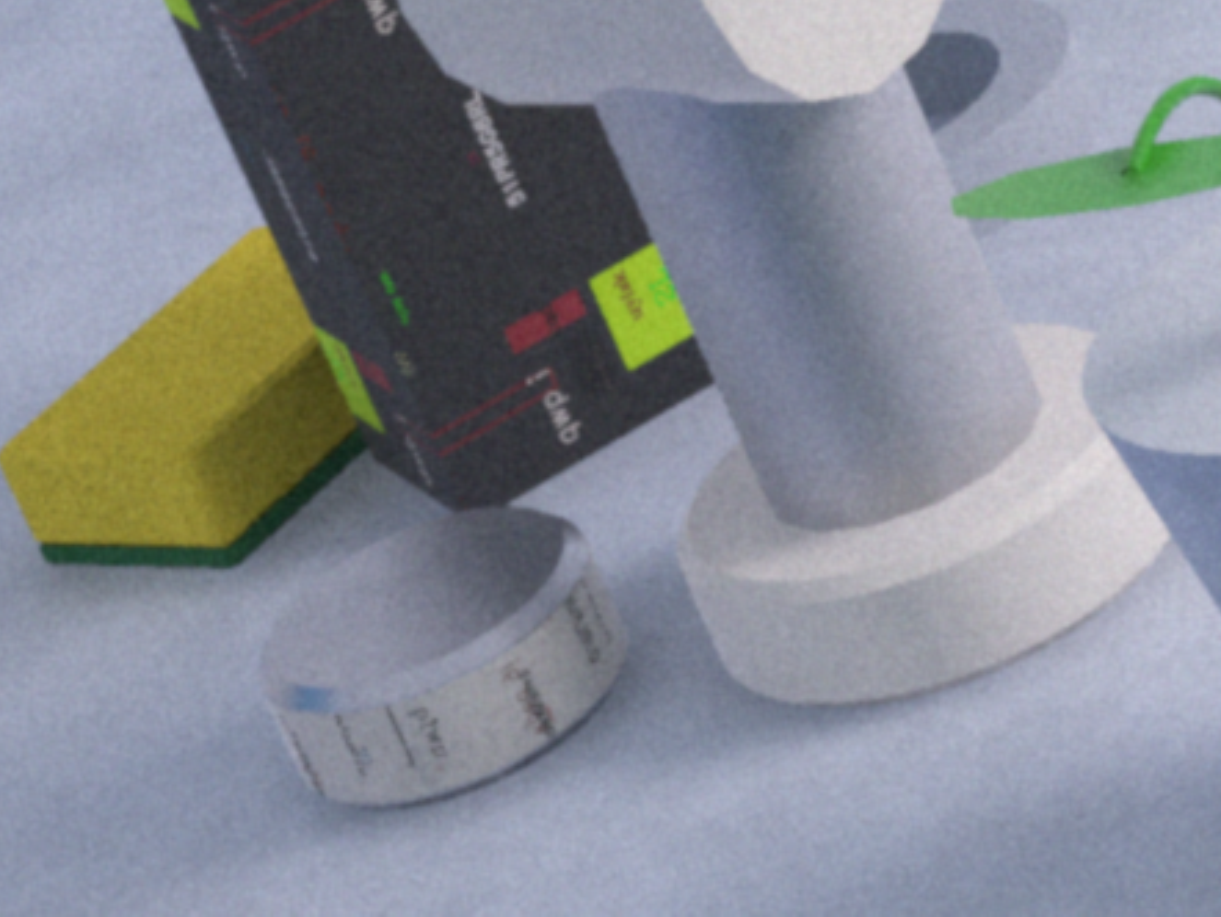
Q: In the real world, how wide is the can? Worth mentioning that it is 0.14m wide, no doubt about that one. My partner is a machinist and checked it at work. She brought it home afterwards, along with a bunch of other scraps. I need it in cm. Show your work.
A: Actual size ~ 14.0 cm (as stated)
There's nothing to calculate: the width is 14.0 cm.
